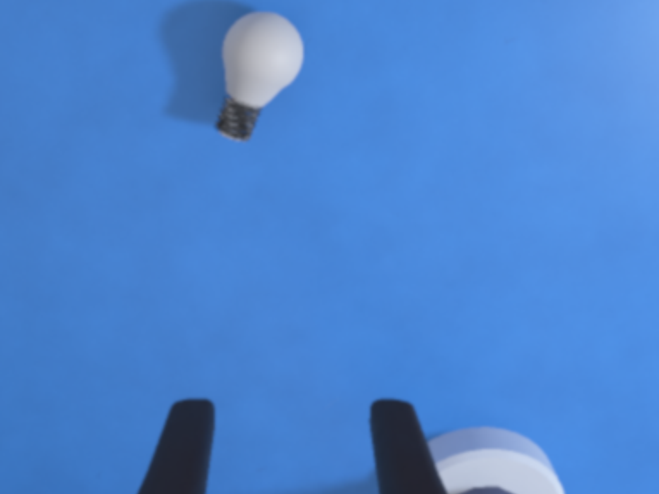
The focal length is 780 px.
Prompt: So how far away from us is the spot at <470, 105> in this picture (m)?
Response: 0.343 m

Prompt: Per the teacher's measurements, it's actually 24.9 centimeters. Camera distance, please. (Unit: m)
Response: 0.249 m

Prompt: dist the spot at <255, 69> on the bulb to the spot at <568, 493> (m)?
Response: 0.219 m

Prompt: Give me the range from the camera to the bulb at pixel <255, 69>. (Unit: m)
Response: 0.215 m

